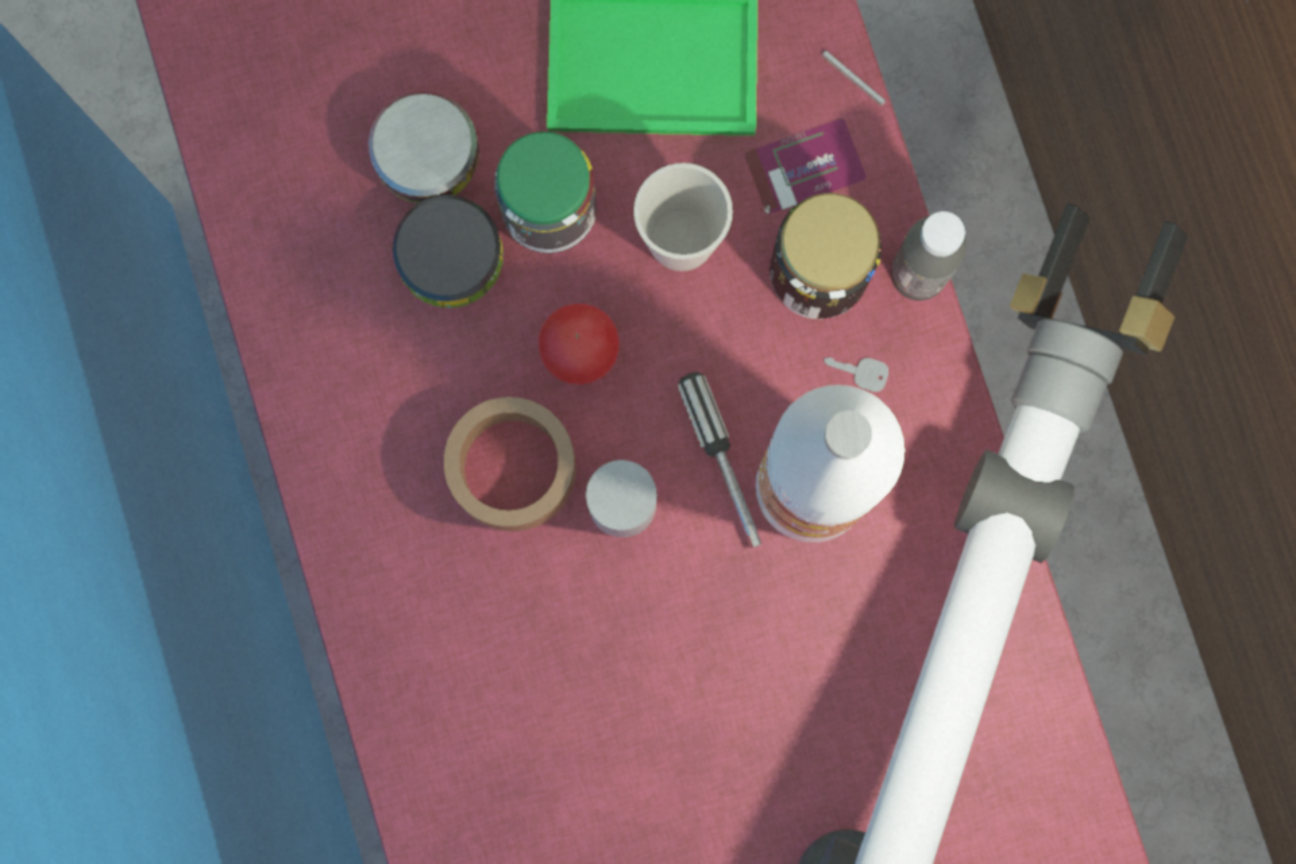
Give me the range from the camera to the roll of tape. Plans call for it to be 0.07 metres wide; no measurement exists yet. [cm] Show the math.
Actual size ≈ 10.3 cm
Opposite edges: (463, 416), (557, 511)
Size in pixels = √((557 - 463)² + (511 - 416)²) = 134 px
Focal length ≈ 2090 px
Distance = focal length · actual size / size in pixels = 2090 · 10.3 / 134 = 160.6 cm
